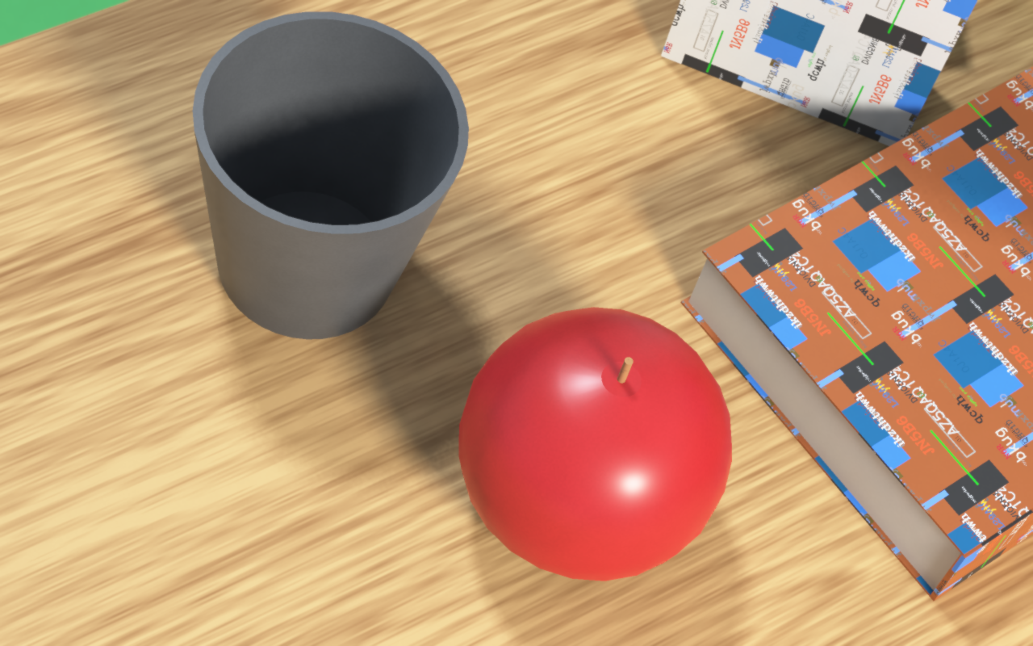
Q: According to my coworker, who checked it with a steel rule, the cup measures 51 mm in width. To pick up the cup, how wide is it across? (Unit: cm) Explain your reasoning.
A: Physical size = 5.1 cm (given)
So the width is 5.1 cm.
